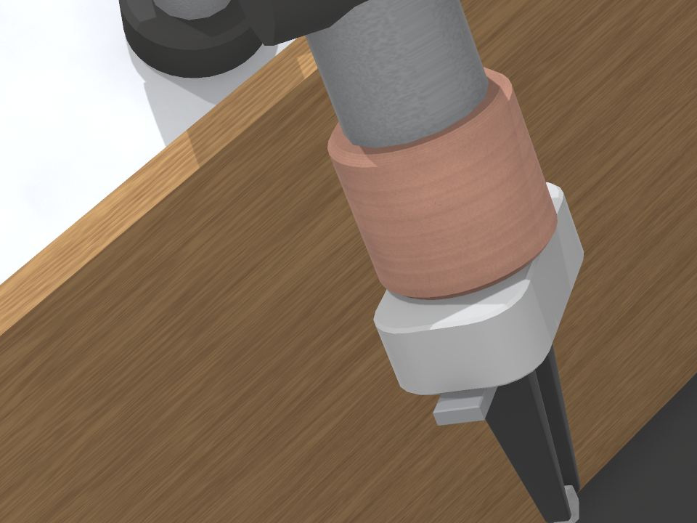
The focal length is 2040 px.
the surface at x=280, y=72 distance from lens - 38.9 inches
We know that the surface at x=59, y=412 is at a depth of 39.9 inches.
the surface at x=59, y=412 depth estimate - 39.9 inches
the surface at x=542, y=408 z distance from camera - 27.6 inches
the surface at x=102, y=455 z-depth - 42.8 inches
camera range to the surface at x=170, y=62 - 44.8 inches
